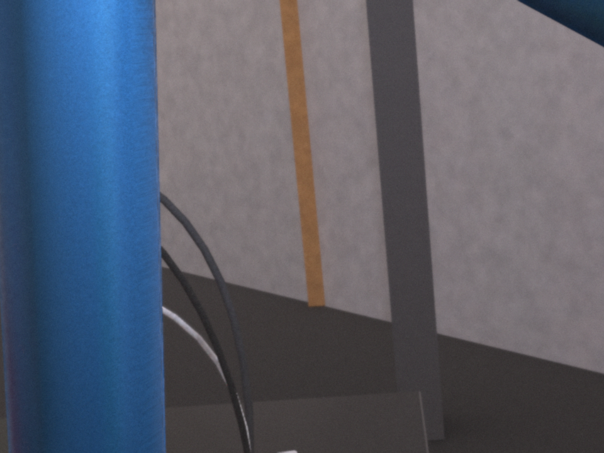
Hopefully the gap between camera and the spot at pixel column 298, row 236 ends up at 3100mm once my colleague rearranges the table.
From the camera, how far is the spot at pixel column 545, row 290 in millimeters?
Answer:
3267mm
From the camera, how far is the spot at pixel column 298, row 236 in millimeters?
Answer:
4178mm
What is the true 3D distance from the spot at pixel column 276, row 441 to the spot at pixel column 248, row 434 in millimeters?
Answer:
171mm
